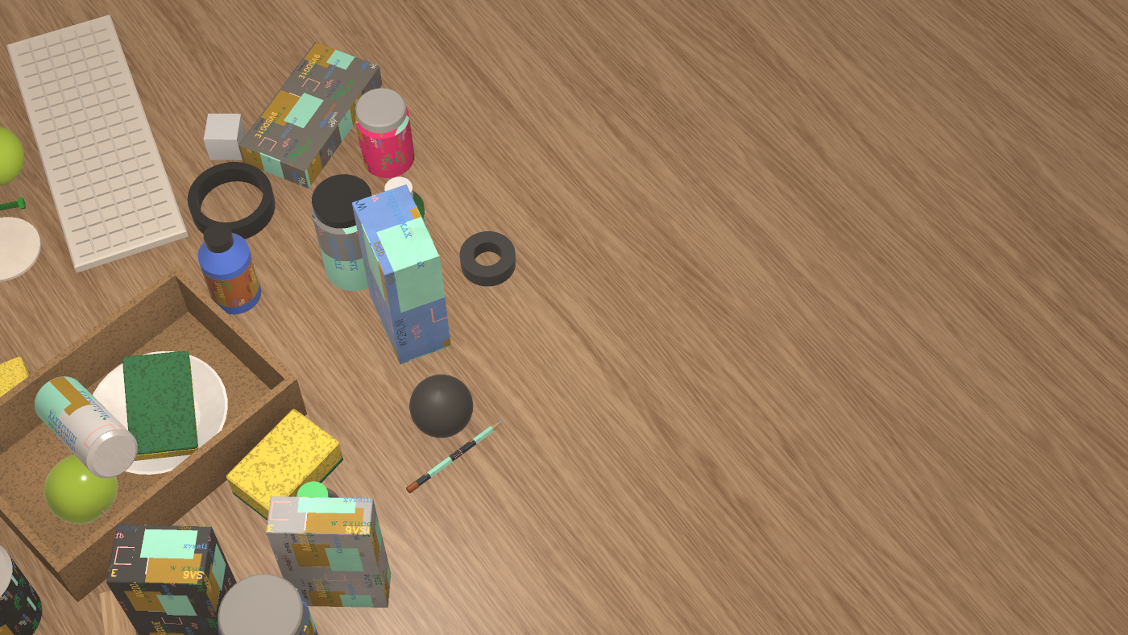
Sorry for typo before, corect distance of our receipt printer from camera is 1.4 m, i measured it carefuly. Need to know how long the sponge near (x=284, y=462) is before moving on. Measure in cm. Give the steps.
Depth ≈ 165.9 cm
Edge pixels: (248, 504), (322, 430)
Size in pixels = √((322 − 248)² + (504 − 430)²) = 105 px
Focal length ≈ 1620 px
True size = depth × size in pixels ÷ focal length = 165.9 × 105 ÷ 1620 = 10.8 cm
